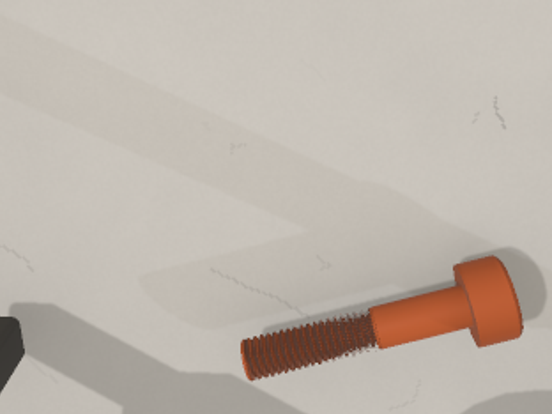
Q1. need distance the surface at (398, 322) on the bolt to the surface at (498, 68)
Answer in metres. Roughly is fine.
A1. about 0.05m

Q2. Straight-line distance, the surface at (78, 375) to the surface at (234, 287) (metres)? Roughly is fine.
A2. about 0.04m

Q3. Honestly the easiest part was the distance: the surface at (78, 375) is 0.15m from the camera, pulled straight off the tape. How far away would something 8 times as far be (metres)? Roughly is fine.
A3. 1.2m

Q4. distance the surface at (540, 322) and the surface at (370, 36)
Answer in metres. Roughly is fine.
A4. about 0.07m

